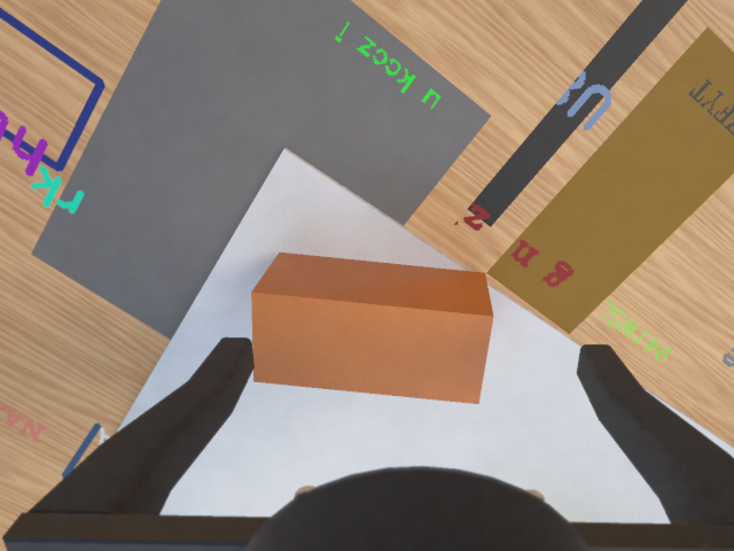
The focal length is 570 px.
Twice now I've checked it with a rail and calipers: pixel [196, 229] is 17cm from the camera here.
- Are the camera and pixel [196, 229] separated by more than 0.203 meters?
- No.
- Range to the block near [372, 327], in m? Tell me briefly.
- The depth is 0.143 meters.
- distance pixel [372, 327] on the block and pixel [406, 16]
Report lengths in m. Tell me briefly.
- 0.078 meters
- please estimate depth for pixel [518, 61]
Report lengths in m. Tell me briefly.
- 0.141 meters from the camera.
